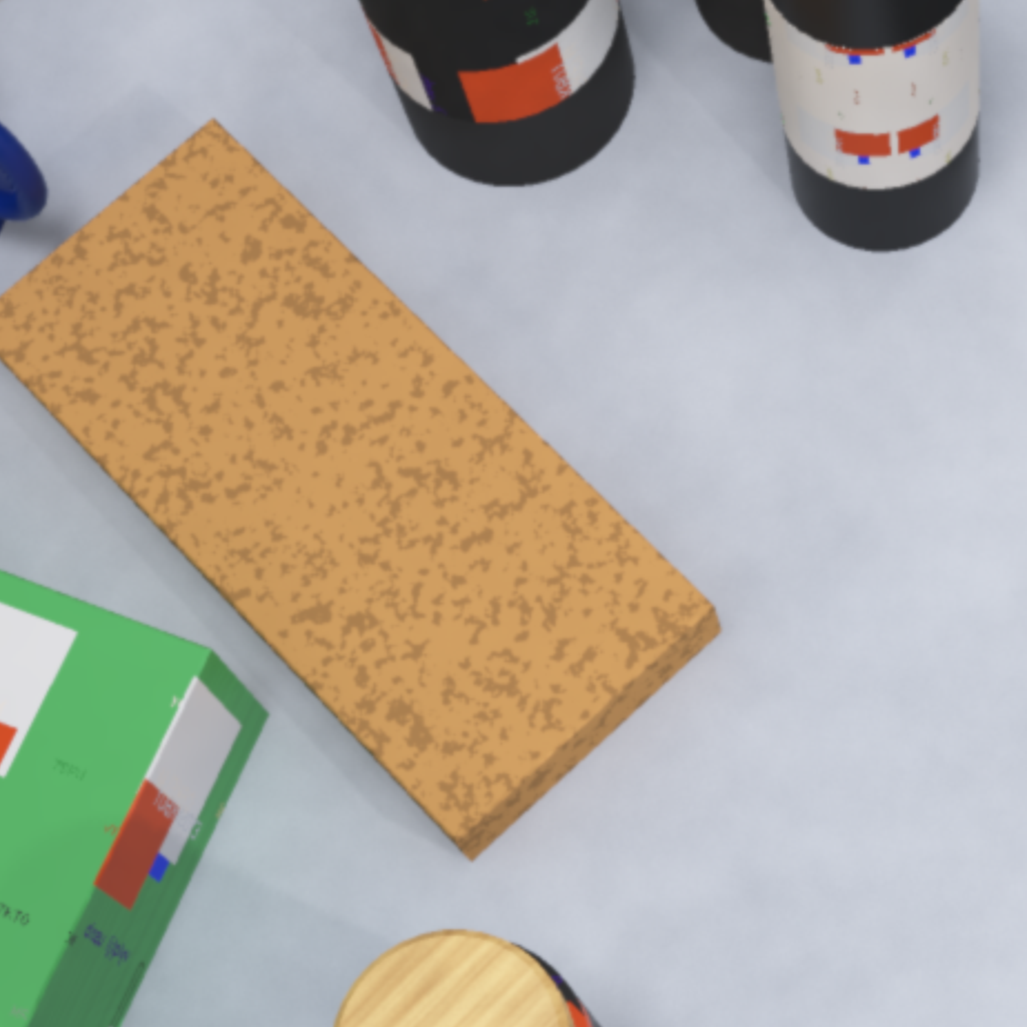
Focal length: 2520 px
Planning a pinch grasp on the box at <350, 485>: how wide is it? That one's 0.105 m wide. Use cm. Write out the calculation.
Actual size = 10.5 cm (as stated)
So the width is 10.5 cm.
